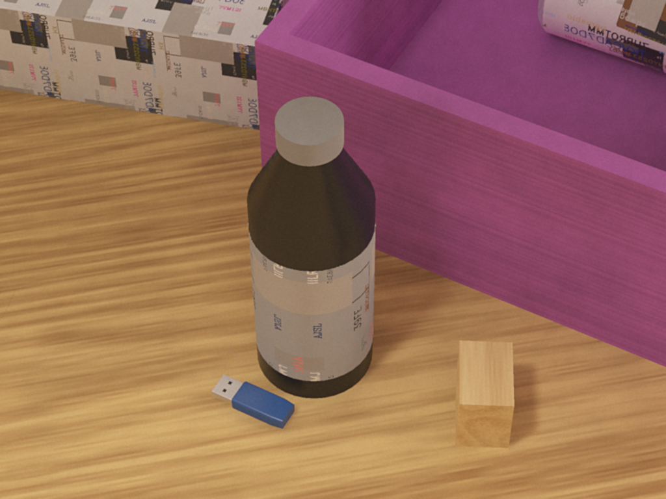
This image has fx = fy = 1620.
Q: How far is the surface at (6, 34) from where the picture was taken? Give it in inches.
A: 36.2in
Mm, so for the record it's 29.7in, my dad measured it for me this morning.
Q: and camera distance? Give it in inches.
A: 29.7in
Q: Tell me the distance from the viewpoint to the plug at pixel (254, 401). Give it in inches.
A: 25.8in
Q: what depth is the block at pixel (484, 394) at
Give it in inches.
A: 24.7in
